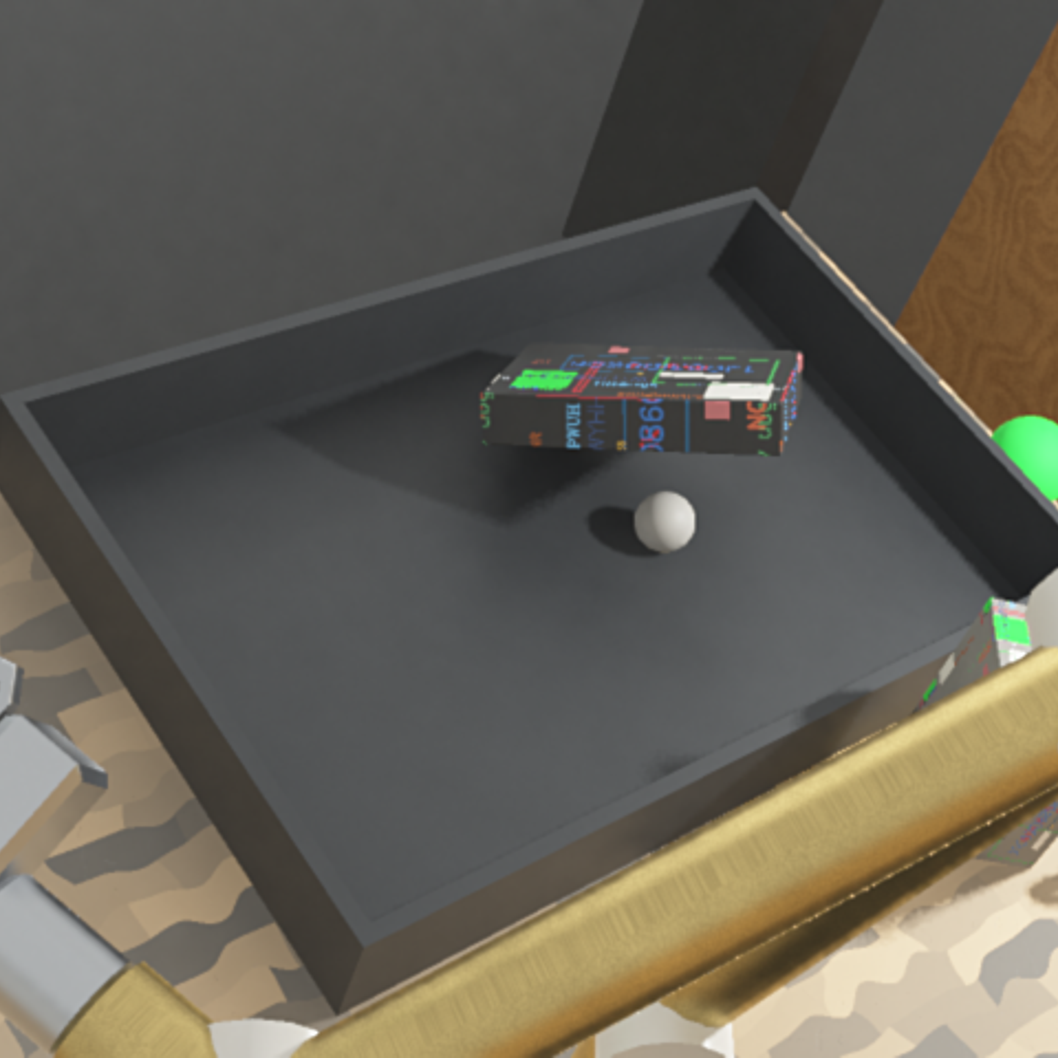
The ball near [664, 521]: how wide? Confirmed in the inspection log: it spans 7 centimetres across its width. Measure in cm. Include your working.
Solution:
True span = 7.0 cm (from the question)
No estimate is needed, so the answer is 7.0 cm.
